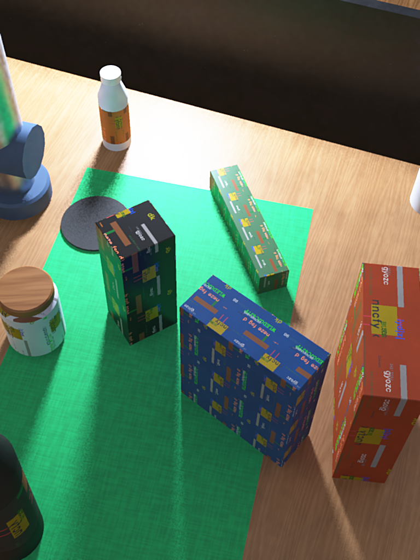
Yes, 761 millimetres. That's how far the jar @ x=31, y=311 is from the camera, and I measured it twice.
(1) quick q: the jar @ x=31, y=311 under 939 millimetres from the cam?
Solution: Yes
